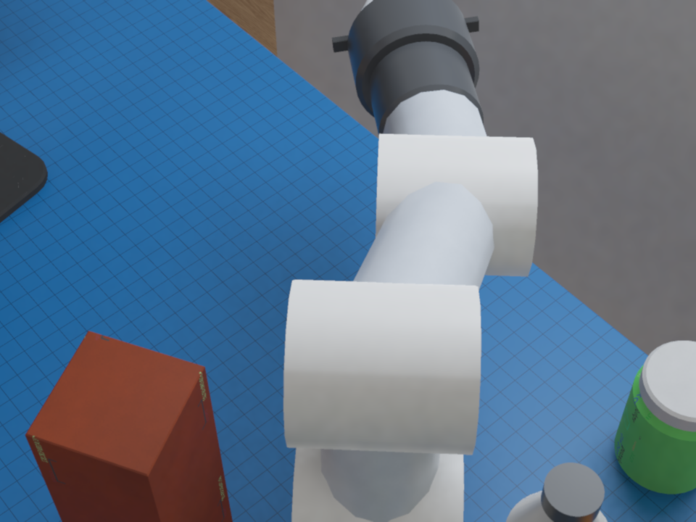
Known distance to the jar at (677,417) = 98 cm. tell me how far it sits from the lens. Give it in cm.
98

